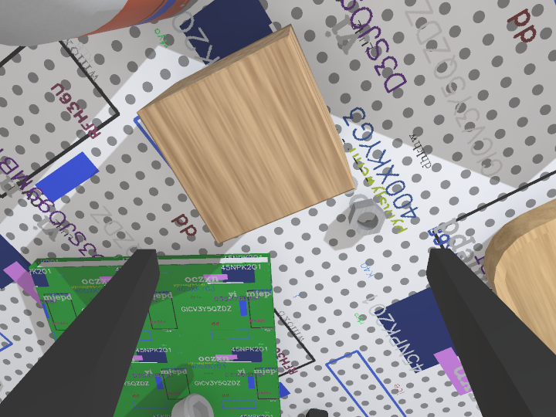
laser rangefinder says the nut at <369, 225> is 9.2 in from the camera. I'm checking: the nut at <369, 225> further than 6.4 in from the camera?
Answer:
Yes.
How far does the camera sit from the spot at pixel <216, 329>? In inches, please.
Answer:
10.3
